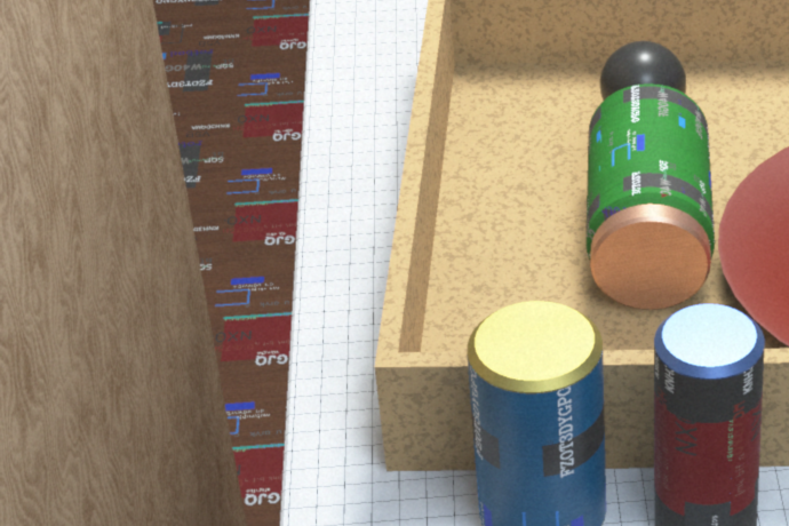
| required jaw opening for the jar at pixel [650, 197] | 2.9 inches. |
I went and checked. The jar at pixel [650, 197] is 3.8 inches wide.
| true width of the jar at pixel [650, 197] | 3.8 inches. |
